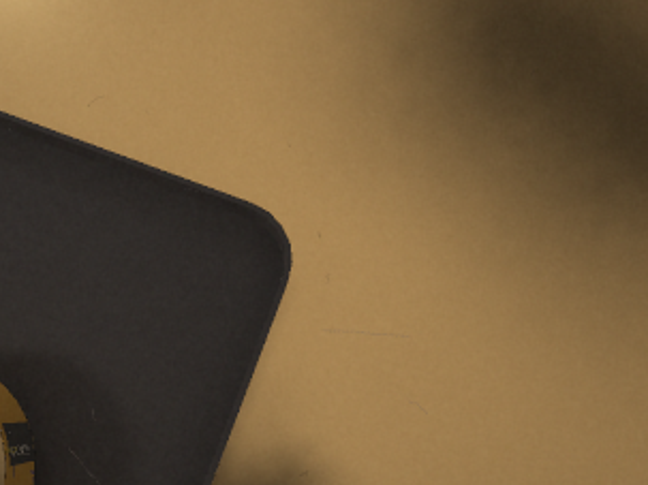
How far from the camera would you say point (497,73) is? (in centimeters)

The camera is 27.3 centimetres from point (497,73).

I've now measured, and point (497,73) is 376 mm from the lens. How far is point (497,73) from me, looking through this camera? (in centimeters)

I'll go with the given 37.6 centimetres.

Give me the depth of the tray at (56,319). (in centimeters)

Depth: 28.6 centimetres.

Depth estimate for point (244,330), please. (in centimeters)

30 centimetres from the camera.

